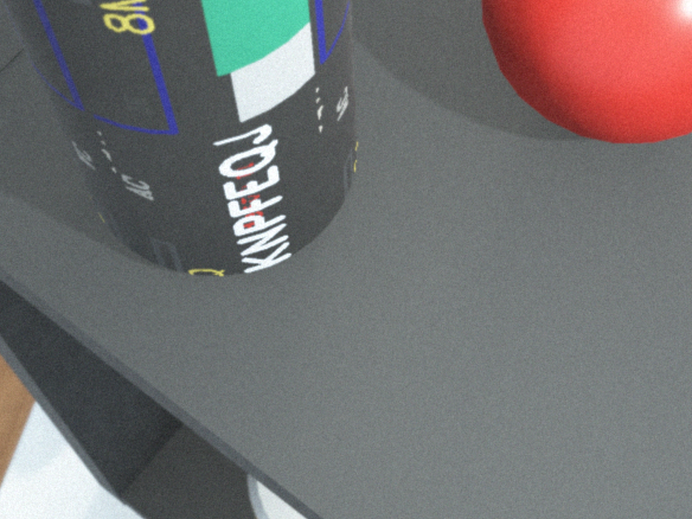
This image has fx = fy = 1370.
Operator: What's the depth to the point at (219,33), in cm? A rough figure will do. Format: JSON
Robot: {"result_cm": 22}
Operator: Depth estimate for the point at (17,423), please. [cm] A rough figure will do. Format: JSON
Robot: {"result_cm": 152}
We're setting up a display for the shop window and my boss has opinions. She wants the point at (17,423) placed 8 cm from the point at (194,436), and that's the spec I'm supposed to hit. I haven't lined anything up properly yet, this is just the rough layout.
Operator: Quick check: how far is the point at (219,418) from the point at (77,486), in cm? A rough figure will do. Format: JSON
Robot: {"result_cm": 34}
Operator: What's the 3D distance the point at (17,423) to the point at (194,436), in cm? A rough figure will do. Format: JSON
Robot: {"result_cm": 96}
